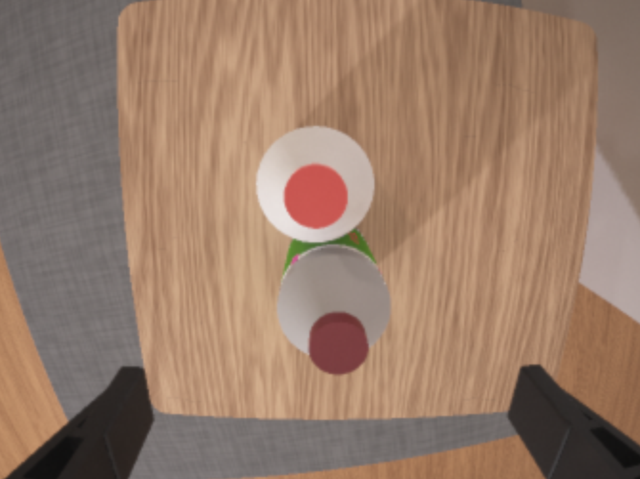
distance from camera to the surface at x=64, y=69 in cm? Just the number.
33.7
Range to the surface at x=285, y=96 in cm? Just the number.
34.8
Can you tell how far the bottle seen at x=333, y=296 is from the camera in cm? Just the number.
23.7
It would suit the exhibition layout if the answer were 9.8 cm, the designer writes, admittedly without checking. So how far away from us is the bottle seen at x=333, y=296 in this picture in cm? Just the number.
23.7
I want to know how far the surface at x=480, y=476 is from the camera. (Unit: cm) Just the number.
141.4
